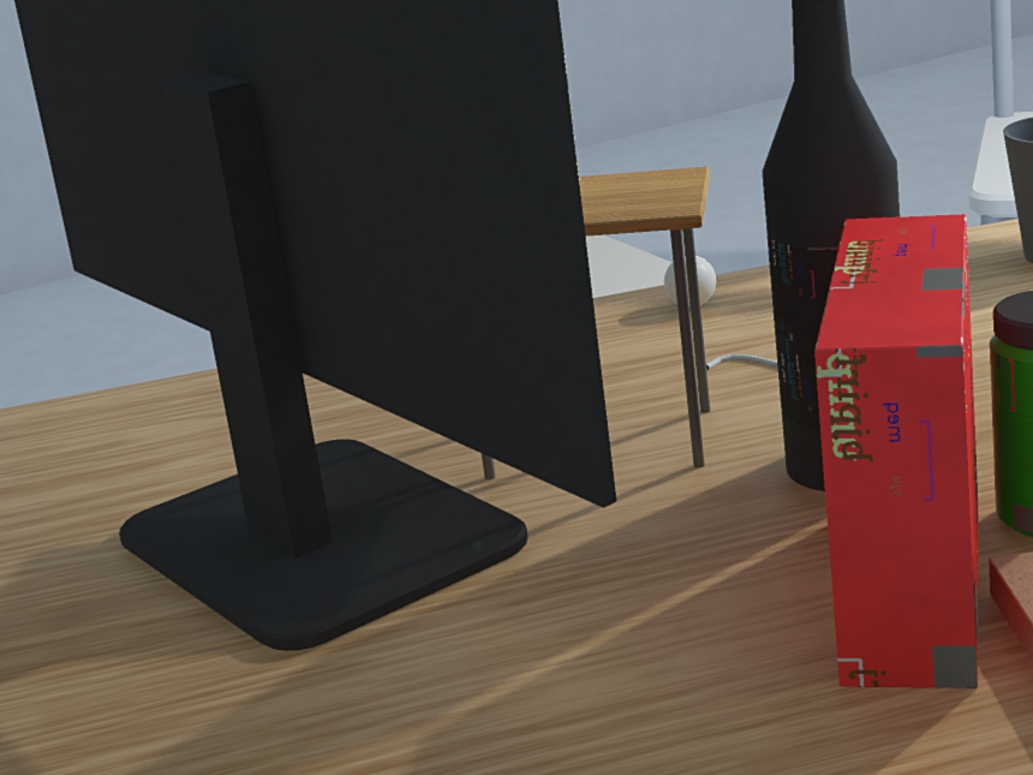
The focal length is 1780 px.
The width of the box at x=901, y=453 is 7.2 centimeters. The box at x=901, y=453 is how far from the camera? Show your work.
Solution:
Physical size ≈ 7.2 cm (your figure)
Endpoints: (822, 457), (976, 450)
Size in pixels = √((976 − 822)² + (457 − 450)²) = 154 px
Depth = focal length × physical size ÷ size in pixels = 1780 × 7.2 ÷ 154 = 83.2 cm
